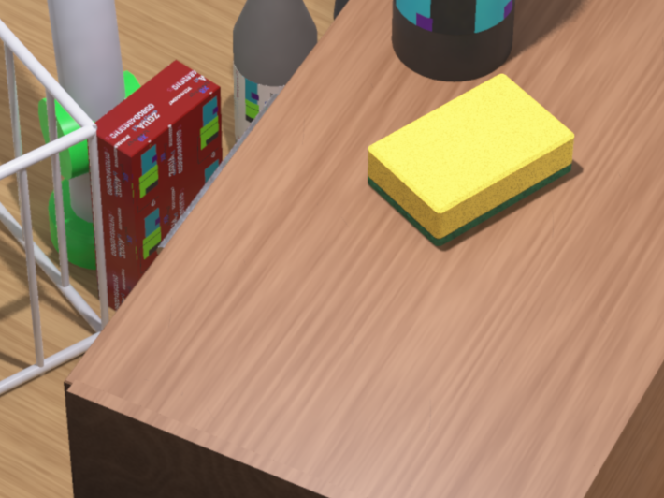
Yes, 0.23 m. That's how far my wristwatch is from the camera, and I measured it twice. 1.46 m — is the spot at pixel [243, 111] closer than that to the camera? no
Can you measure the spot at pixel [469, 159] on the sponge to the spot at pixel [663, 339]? Around 0.16 m, point to point.
